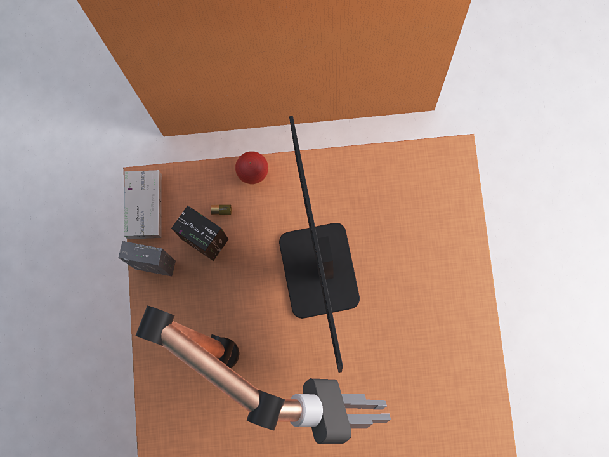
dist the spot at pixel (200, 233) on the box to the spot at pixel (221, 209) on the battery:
15 centimetres
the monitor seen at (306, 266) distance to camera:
220 centimetres
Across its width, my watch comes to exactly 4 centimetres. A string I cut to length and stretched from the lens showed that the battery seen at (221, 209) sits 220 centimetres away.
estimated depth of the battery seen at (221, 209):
220 centimetres
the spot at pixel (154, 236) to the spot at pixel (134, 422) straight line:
87 centimetres
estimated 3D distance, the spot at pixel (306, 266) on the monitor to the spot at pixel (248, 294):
16 centimetres
